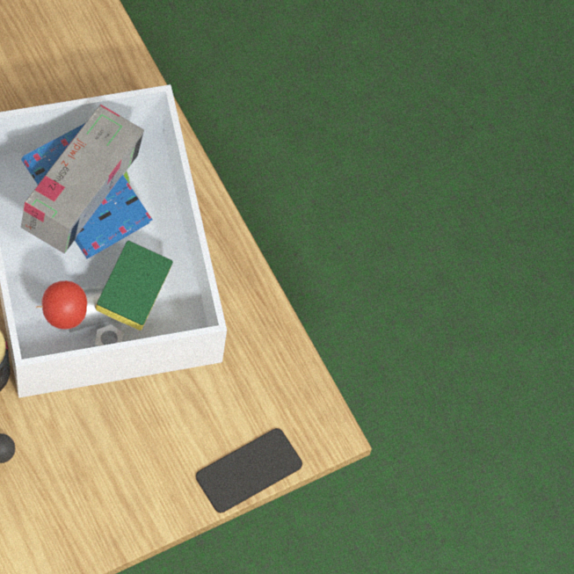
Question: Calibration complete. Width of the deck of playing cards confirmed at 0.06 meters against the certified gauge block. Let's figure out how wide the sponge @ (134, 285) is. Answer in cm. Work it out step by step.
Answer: Depth ≈ 312.6 cm
Opposite edges: (111, 274), (157, 296)
Apparent size = √((157 − 111)² + (296 − 274)²) = 51 px
Focal length ≈ 2170 px
Actual size = depth × apparent size ÷ focal length = 312.6 × 51 ÷ 2170 = 7.3 cm
